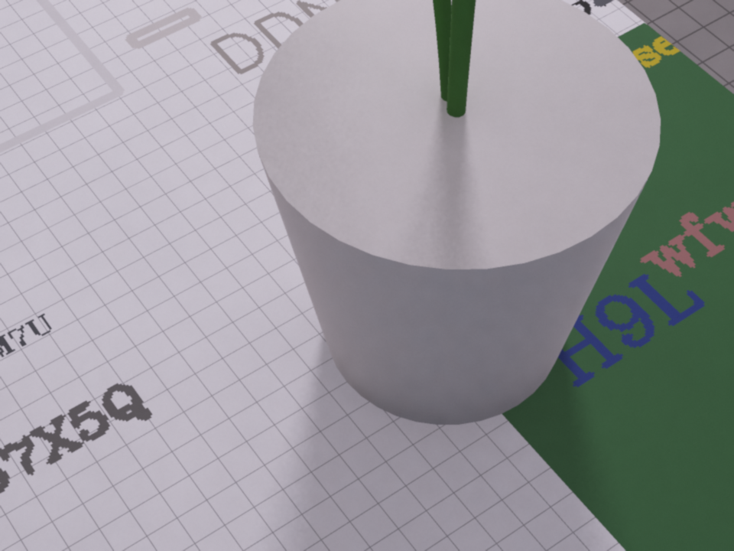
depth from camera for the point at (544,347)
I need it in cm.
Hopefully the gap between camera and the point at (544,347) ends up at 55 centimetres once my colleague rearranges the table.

31.8

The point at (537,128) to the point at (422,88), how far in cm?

2.7

